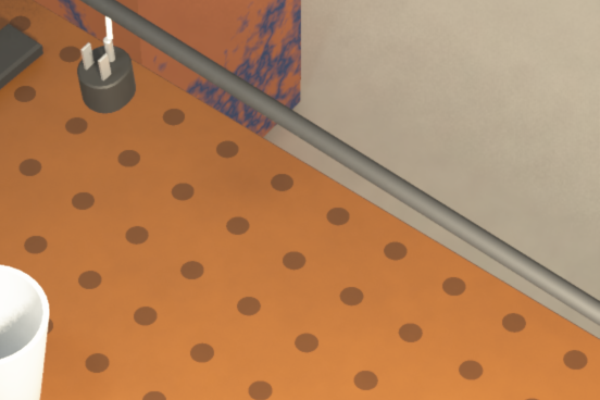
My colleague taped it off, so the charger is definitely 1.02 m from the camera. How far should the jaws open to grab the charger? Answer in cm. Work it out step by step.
Depth = 102.0 cm (from the question)
Edge pixels: (78, 80), (133, 70)
Size in the image = sqrt((133 - 78)**2 + (80 - 70)**2) = 56 px
Focal length ~ 2560 px
Real size = depth * size in the image / focal length = 102.0 * 56 / 2560 = 2.2 cm
